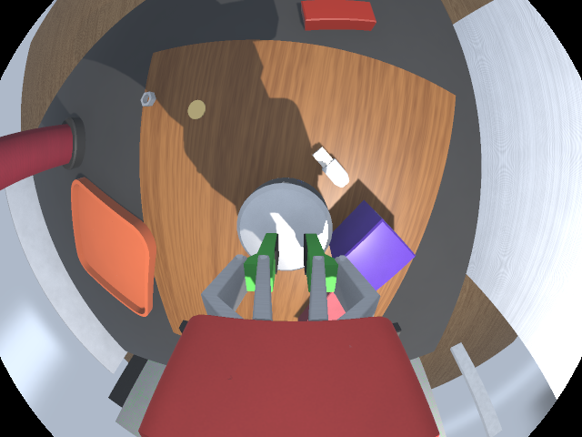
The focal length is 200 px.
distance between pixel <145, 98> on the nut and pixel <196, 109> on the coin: 7.6 cm
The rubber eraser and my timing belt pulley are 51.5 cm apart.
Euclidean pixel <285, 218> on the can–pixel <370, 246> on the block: 7.2 cm
